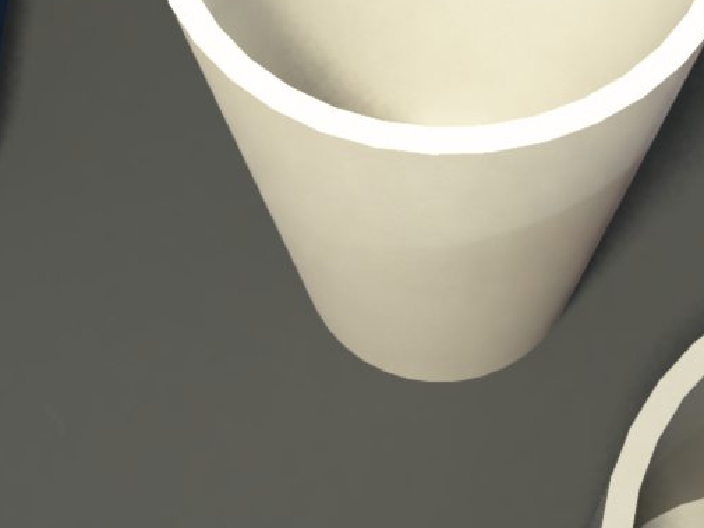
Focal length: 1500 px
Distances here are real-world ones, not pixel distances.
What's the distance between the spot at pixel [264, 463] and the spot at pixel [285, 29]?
approximately 7.2 cm
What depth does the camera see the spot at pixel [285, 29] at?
approximately 21.4 cm
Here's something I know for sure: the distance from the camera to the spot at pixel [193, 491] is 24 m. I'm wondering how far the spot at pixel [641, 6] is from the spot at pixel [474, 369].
approximately 7.1 cm
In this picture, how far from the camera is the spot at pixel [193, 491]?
About 24.2 cm, going by the photo. Is 24 m a typo?
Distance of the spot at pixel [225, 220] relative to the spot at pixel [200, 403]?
approximately 3.3 cm
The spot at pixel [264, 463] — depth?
approximately 24.3 cm
